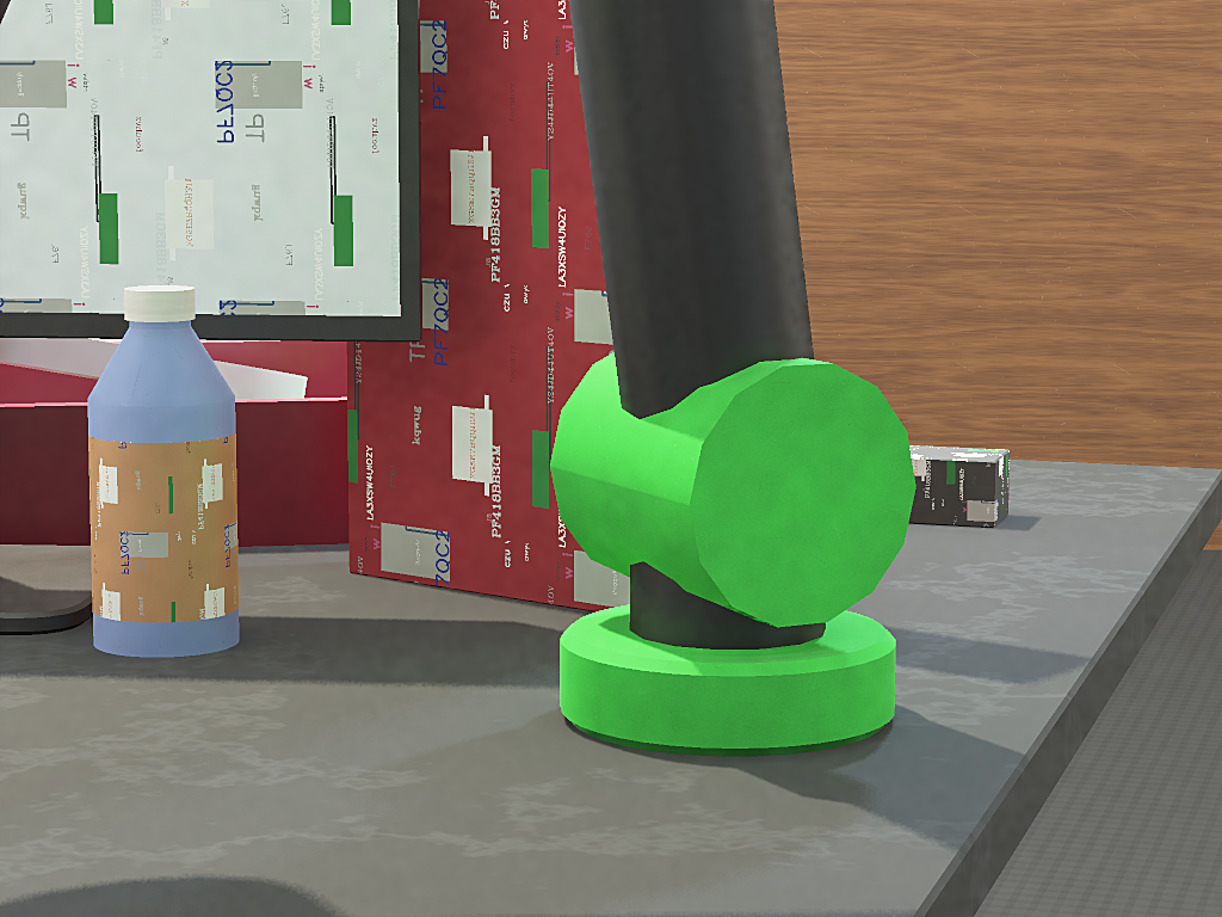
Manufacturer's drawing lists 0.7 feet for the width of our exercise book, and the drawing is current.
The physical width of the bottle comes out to 0.2 feet.
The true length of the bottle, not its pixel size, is 0.5 feet.
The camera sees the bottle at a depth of 4 feet.
